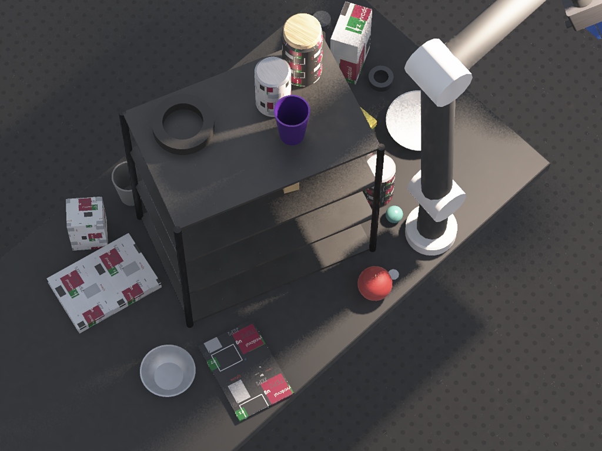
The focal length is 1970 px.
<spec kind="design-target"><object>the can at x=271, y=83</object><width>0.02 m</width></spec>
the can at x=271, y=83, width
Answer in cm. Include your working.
Distance from the camera ≈ 358.8 cm
Edges: (255, 86), (290, 86)
Span in pixels = 290 − 255 = 35 px
True span = distance from the camera × span in pixels / focal length = 358.8 × 35 / 1970 = 6.4 cm
